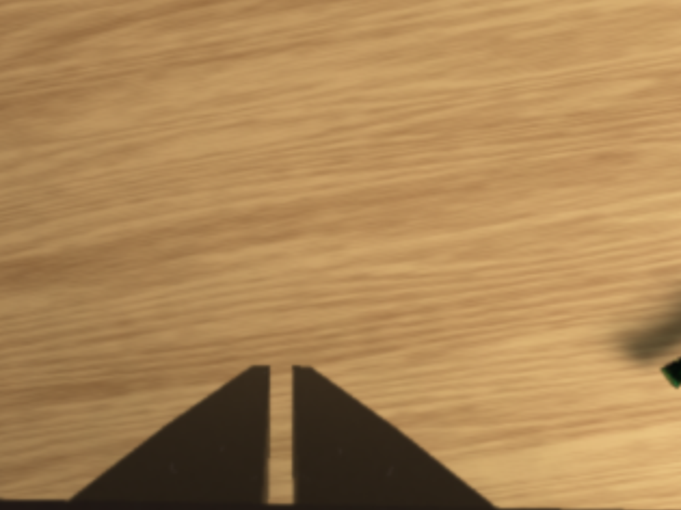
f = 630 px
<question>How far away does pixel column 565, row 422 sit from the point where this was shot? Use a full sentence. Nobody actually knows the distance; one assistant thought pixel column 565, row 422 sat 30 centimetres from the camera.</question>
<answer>Measured from the camera, pixel column 565, row 422 is 24.3 centimetres away.</answer>
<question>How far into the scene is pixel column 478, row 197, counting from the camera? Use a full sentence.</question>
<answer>Seen from the camera, pixel column 478, row 197 lies at a depth of 21.9 centimetres.</answer>
